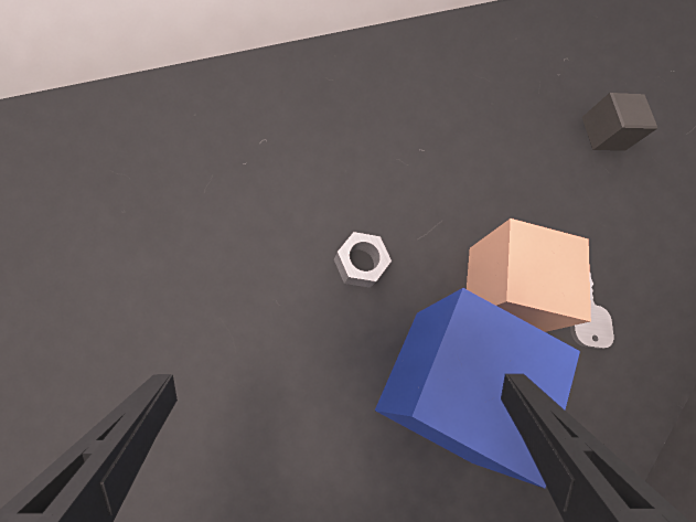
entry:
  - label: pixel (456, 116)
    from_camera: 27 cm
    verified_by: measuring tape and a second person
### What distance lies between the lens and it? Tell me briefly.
Measured from the camera, pixel (456, 116) is 27 cm away.

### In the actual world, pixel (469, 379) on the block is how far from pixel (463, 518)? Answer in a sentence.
From pixel (469, 379) on the block to pixel (463, 518) it is 9 cm.

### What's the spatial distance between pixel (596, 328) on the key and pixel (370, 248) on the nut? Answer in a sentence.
Measured point to point, pixel (596, 328) on the key and pixel (370, 248) on the nut are 14 cm apart.

